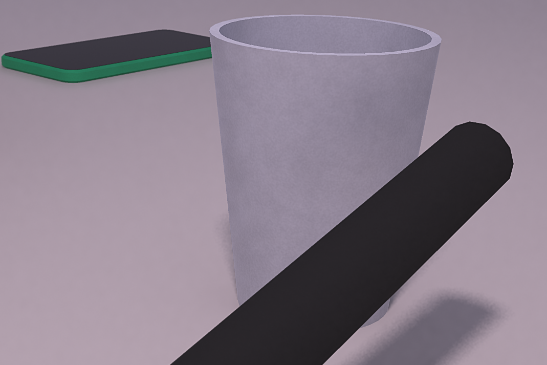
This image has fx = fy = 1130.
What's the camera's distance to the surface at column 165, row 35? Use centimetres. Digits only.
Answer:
81.5
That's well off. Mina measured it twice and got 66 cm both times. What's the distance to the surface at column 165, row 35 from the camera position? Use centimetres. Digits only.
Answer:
66
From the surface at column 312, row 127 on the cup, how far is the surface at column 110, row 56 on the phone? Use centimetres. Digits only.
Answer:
34.5
